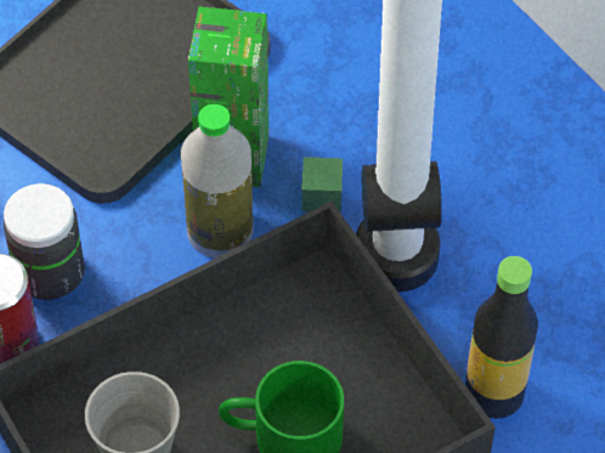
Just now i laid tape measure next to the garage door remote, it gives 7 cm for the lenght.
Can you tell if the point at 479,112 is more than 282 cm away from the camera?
no
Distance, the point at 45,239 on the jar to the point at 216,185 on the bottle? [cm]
18 cm
